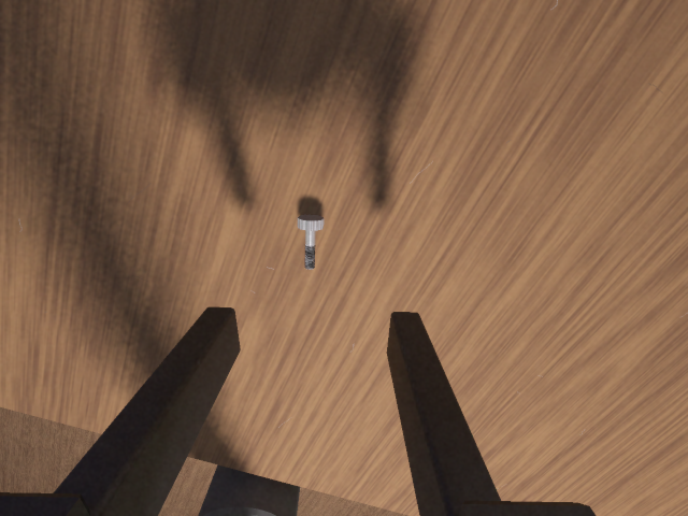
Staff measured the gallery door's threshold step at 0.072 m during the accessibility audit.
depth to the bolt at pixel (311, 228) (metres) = 0.15
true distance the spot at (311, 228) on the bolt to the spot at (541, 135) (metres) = 0.13
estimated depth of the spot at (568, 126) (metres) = 0.14
